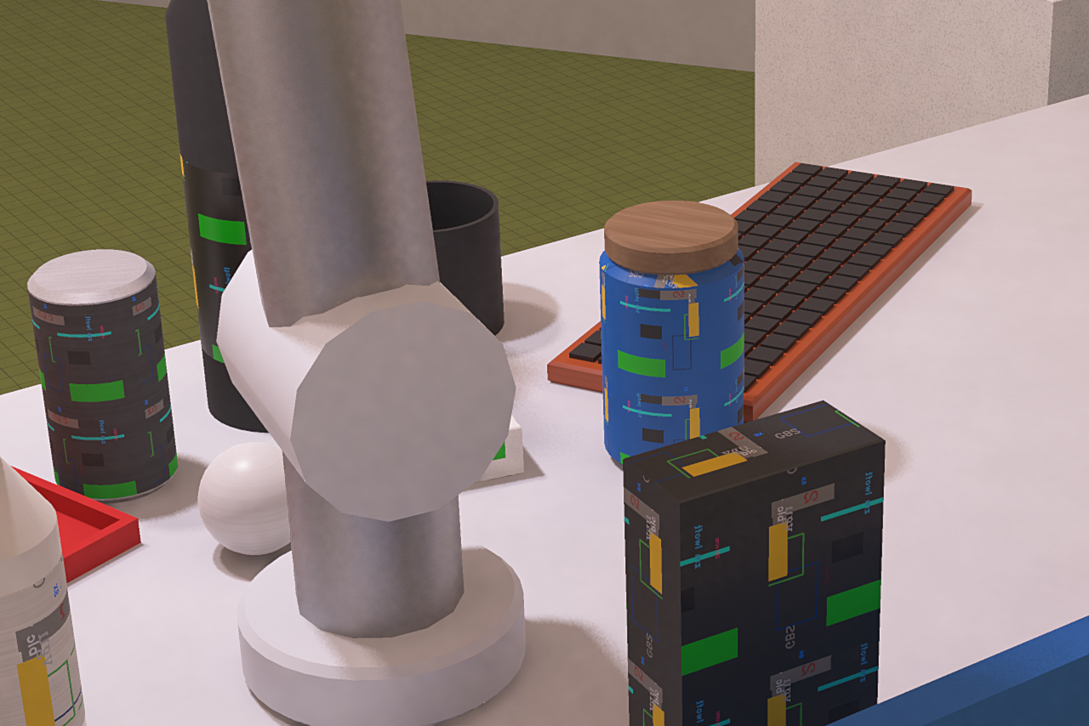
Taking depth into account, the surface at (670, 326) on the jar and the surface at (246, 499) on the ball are 23 cm apart.
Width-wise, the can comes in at 6 cm.
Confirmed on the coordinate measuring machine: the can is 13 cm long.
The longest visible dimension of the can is 13 cm.
